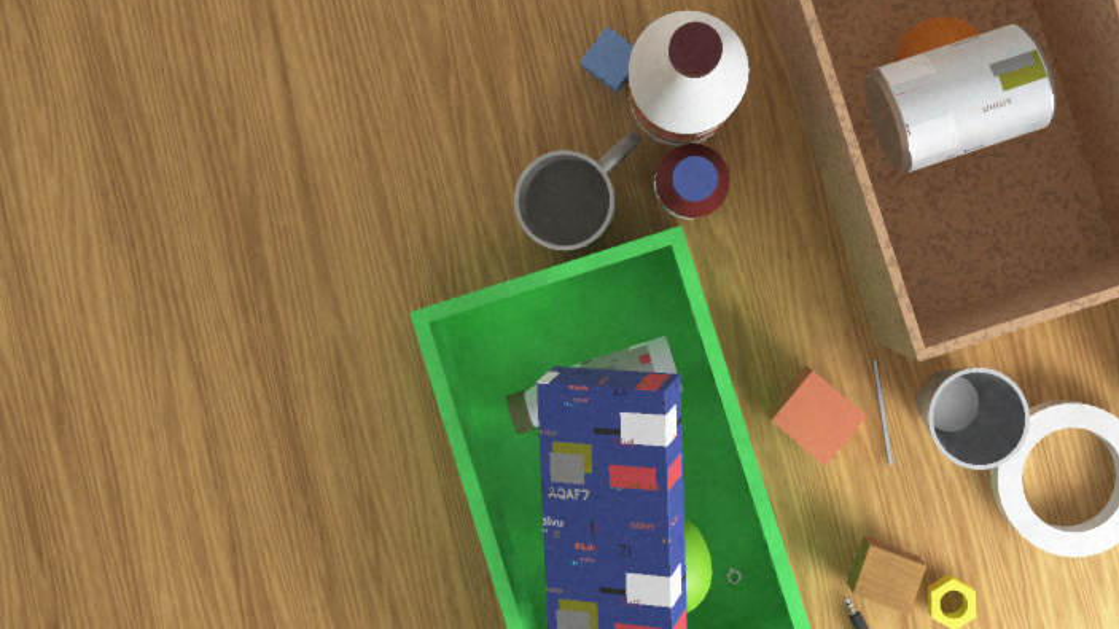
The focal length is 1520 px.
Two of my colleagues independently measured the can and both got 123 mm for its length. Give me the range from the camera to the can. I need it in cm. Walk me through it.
Actual size: about 12.3 cm (from the question)
Endpoints: (873, 126), (1050, 68)
Size in pixels = sqrt((1050 - 873)^2 + (126 - 68)^2) = 186 px
Depth = focal length * actual size / size in pixels = 1520 * 12.3 / 186 = 100.5 cm
